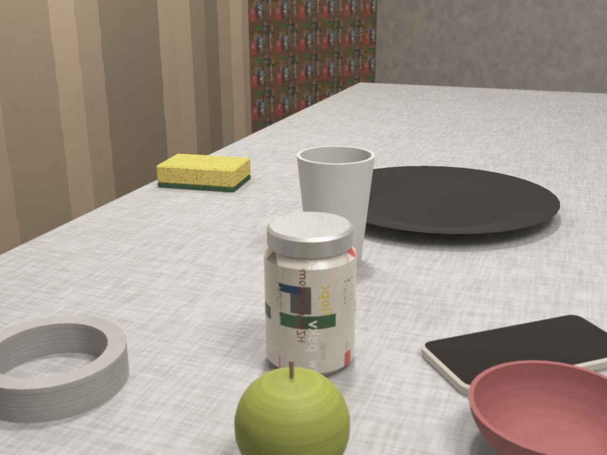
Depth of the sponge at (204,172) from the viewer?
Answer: 36.1 inches
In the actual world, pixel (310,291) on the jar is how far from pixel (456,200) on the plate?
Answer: 17.4 inches
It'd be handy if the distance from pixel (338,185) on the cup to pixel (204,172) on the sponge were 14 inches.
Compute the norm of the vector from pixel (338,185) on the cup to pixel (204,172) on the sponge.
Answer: 12.8 inches
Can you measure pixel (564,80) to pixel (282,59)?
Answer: 66.4 inches
